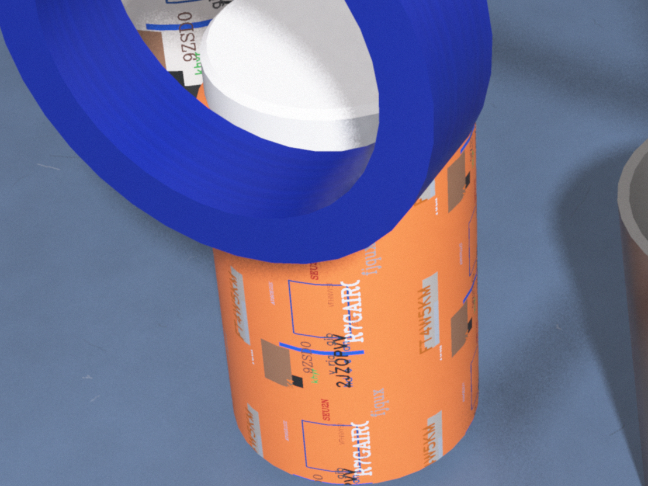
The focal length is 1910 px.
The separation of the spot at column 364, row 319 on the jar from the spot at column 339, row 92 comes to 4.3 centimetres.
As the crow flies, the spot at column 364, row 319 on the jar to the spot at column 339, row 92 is 4.3 centimetres.
